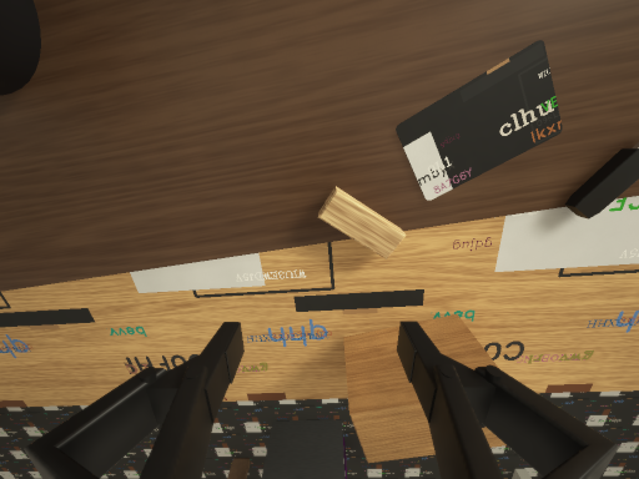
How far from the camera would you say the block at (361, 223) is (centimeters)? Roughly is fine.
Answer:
15 cm
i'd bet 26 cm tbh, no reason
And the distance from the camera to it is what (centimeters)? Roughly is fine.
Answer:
15 cm
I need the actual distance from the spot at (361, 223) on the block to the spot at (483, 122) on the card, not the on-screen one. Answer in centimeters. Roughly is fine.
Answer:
9 cm
